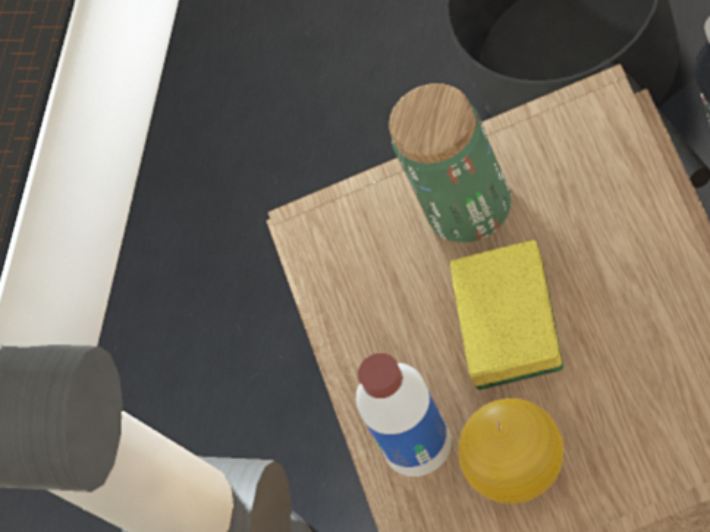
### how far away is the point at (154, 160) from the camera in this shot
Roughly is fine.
2.9 meters

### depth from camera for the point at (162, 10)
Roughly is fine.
2.4 meters

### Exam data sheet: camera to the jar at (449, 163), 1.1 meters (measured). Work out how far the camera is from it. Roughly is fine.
1.1 meters

